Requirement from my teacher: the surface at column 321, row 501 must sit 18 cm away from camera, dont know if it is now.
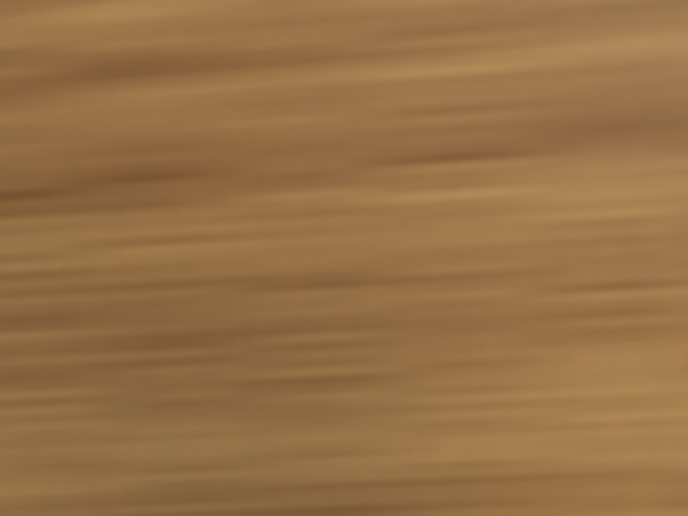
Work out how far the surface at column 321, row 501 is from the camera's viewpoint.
Roughly 11.4 cm
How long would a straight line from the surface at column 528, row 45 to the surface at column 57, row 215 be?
Roughly 5.4 cm
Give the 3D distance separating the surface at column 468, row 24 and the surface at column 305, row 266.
Roughly 3.1 cm
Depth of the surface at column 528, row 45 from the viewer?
Roughly 10 cm
